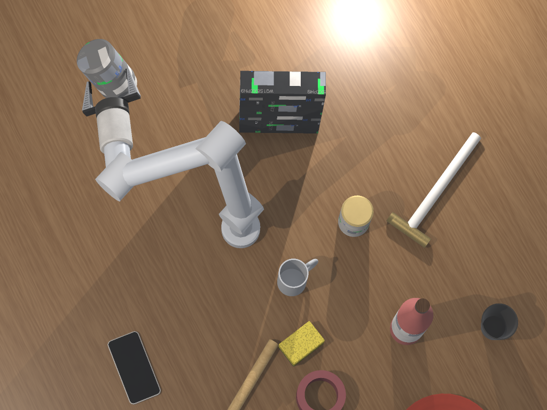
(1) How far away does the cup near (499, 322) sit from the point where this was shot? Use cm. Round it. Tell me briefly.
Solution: 343 centimeters from the camera.
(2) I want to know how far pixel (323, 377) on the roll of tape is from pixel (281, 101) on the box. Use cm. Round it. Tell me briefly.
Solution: ~63 centimeters
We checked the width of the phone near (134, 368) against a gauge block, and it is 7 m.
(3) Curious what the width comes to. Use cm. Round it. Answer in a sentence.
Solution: That 7 m doesn't fit this picture. I'd estimate 7 centimeters.
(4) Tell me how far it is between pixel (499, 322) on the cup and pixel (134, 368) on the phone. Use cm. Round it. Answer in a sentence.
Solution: The distance is about 85 centimeters.
